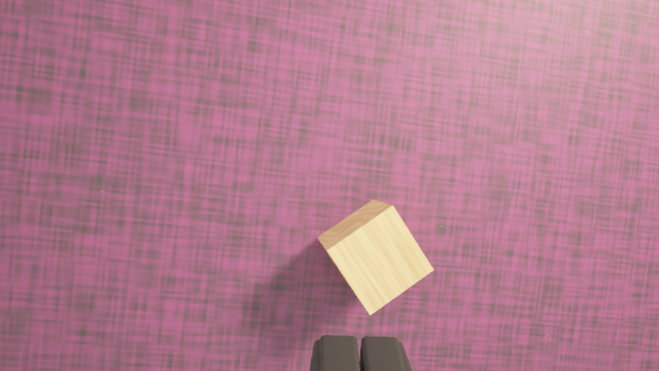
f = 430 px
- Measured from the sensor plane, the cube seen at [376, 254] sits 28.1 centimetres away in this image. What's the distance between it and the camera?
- 28.1 centimetres
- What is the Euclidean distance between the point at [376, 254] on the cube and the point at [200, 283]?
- 13.2 centimetres
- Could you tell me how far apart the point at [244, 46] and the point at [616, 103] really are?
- 30.6 centimetres
